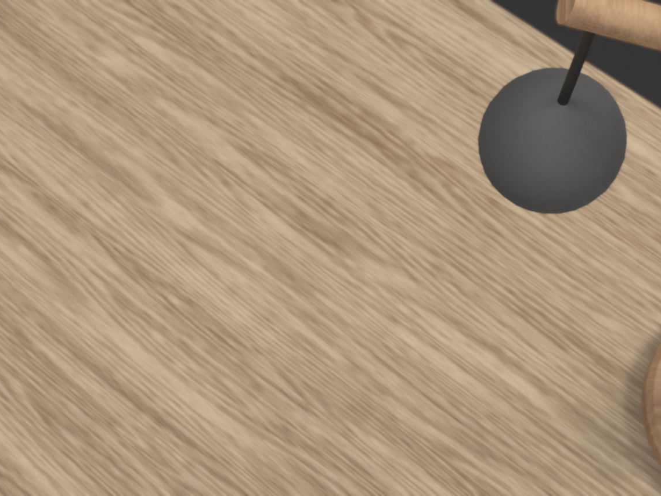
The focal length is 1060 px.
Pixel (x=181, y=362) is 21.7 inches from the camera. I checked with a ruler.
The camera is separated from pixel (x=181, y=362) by 21.7 inches.
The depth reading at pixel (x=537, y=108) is 11.5 inches.
